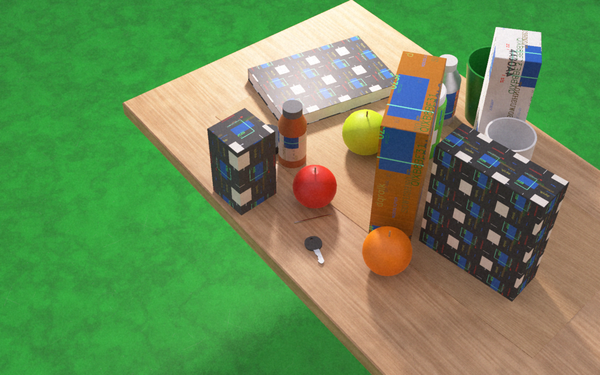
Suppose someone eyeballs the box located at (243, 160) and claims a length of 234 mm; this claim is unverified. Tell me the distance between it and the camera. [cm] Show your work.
Actual size ≈ 14.8 cm
Edges: (239, 110), (249, 210)
Apparent size = √((249 − 239)² + (210 − 110)²) = 100 px
Focal length ≈ 800 px
Depth = focal length × actual size / apparent size = 800 × 14.8 / 100 = 118.4 cm
